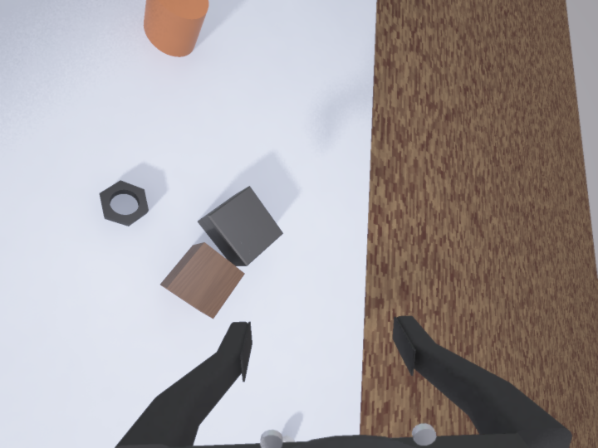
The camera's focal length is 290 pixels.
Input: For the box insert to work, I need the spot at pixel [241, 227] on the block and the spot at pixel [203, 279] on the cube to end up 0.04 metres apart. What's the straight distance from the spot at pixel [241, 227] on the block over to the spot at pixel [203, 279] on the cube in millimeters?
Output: Close to 44 millimetres.
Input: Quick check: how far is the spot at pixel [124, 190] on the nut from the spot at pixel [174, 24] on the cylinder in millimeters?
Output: Somewhere around 120 millimetres.
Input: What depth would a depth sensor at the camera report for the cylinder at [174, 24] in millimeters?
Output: About 198 millimetres.
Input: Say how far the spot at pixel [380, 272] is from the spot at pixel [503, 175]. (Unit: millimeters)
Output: My estimate is 1599 millimetres.
